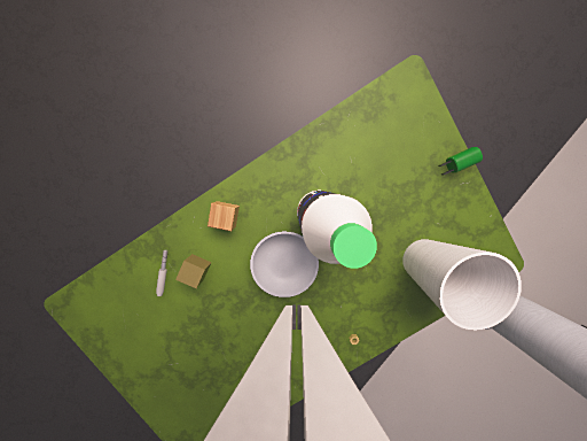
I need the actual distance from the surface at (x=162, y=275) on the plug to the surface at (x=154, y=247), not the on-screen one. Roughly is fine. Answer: Approximately 4 cm
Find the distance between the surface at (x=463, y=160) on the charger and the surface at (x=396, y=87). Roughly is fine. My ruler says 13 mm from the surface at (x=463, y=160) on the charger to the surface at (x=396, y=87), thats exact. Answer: I think there's been a mix-up: it looks like 13 cm, not 13 mm.
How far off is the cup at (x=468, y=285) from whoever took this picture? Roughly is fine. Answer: Approximately 32 cm
